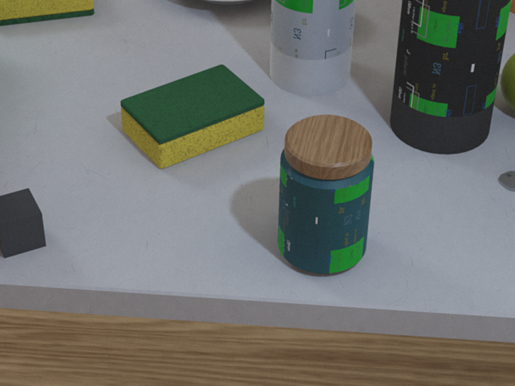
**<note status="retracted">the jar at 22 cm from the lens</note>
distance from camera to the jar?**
Approx. 85.9 cm

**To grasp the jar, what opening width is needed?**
Approx. 6.8 cm

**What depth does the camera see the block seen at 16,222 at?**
Approx. 91.9 cm

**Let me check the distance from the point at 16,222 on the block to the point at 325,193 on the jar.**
Approx. 24.1 cm

